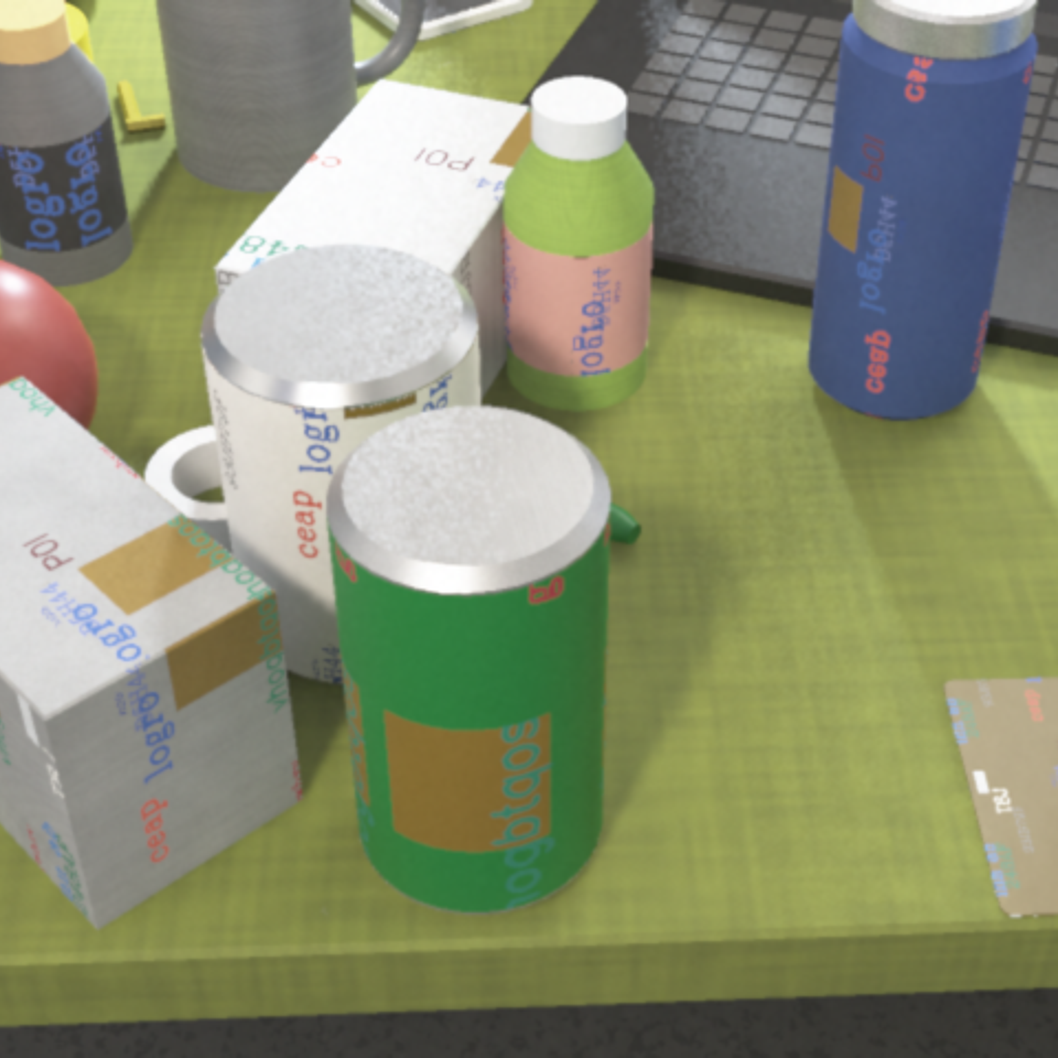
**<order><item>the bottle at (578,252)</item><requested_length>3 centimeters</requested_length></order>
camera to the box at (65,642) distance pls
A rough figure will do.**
Approximately 46 centimeters.

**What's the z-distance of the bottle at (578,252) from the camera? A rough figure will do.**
Approximately 62 centimeters.

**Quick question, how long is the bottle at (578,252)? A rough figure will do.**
Approximately 11 centimeters.

